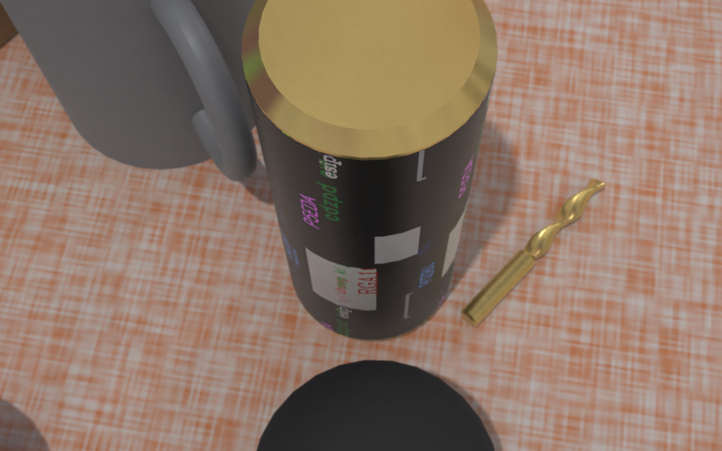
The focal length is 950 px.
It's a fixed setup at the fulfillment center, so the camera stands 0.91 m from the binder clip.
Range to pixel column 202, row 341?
0.307 m
